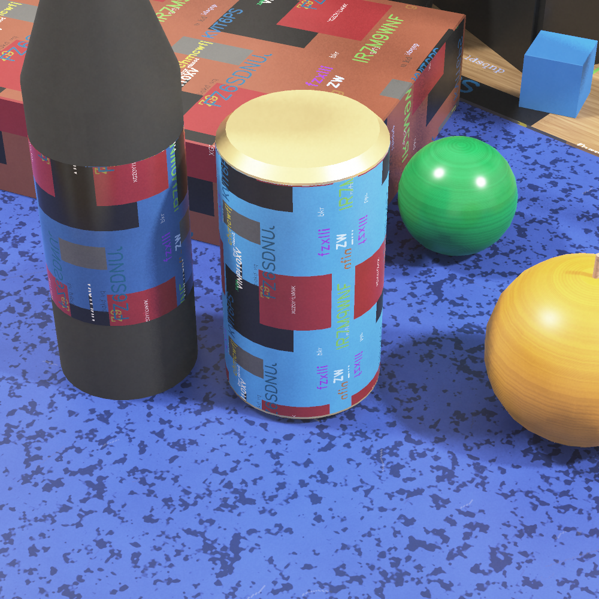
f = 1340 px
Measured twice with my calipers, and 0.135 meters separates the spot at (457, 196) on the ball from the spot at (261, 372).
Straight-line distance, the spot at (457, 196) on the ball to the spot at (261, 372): 0.135 meters.
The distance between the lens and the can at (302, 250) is 0.499 meters.
